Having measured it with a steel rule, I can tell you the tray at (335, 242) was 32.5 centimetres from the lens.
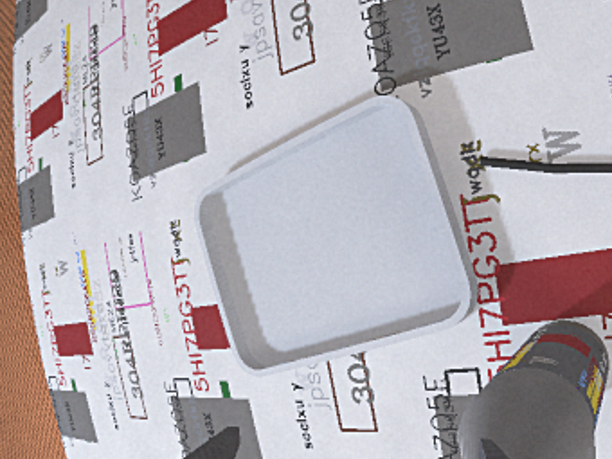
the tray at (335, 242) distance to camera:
32.5 centimetres
